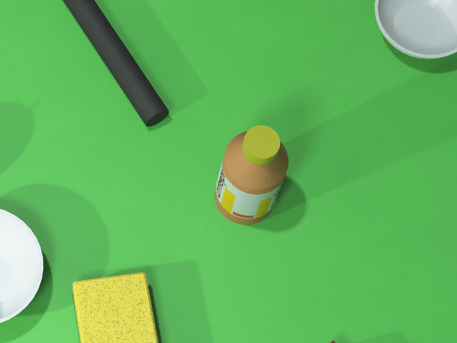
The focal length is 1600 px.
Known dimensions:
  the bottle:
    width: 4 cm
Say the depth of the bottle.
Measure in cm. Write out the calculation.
Physical size = 4.0 cm (your figure)
Endpoints: (221, 164), (281, 184)
Apparent size = √((281 - 221)² + (184 - 164)²) = 63 px
Depth = focal length · physical size / apparent size = 1600 · 4.0 / 63 = 101.6 cm
